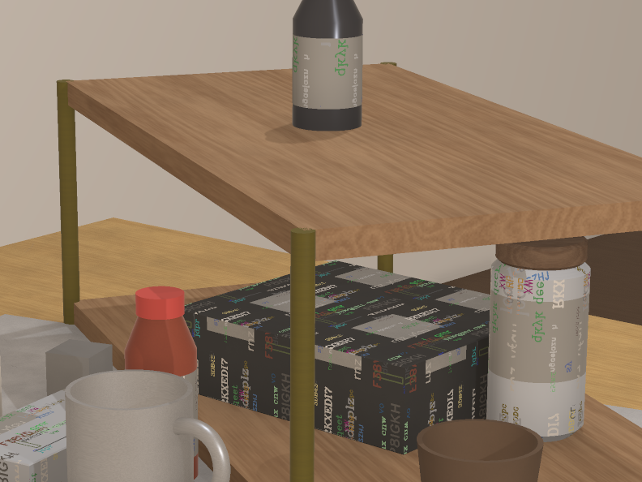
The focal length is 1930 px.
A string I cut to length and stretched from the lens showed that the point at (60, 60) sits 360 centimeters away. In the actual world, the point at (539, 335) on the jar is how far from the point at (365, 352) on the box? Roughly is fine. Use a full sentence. Going straight from the point at (539, 335) on the jar to the point at (365, 352) on the box covers 10 centimeters.
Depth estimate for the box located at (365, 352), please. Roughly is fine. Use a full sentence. The box located at (365, 352) sits 110 centimeters from the camera.
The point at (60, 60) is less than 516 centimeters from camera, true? Yes
